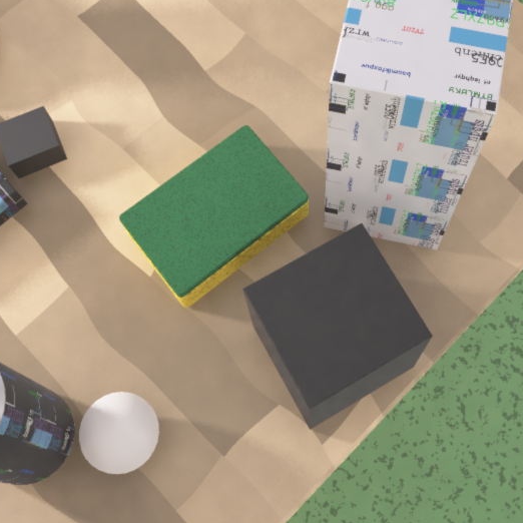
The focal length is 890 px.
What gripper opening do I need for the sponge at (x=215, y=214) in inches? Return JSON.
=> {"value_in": 2.6}
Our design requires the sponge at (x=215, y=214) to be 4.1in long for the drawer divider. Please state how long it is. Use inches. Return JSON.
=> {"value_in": 3.8}
